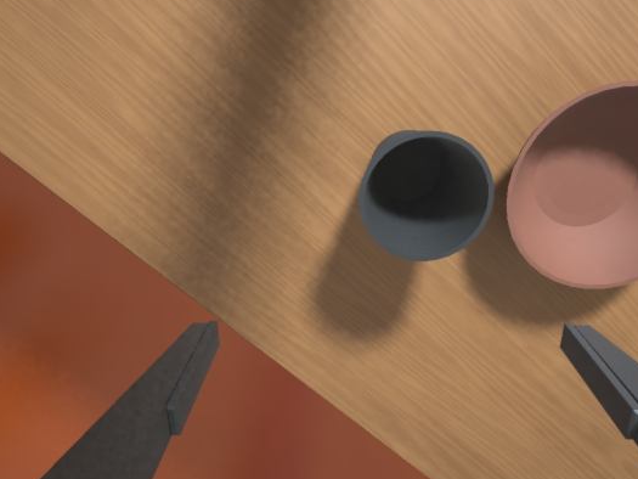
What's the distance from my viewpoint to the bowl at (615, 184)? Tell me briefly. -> Somewhere near 31.9 cm.
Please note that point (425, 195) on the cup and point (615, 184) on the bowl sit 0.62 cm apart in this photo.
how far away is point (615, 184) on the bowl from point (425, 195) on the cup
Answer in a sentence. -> It looks closer to 13.2 cm, so I'd double-check that 0.62 cm.
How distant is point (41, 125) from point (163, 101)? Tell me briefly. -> Around 8.4 cm.
